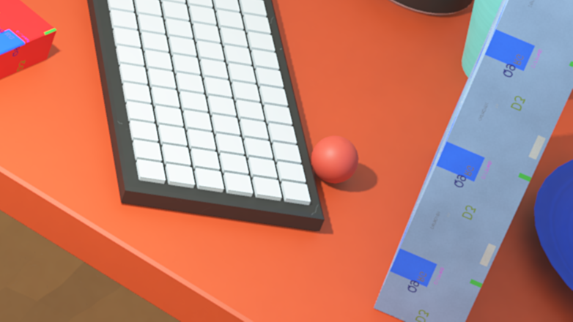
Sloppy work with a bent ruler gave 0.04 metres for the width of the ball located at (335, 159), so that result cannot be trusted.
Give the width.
0.03 metres
